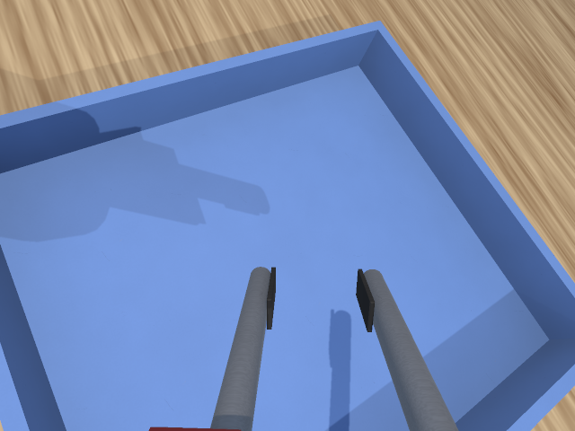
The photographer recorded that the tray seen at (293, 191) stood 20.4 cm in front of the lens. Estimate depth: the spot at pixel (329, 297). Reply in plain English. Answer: That's 18.6 cm.
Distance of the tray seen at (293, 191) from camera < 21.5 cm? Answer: Yes.
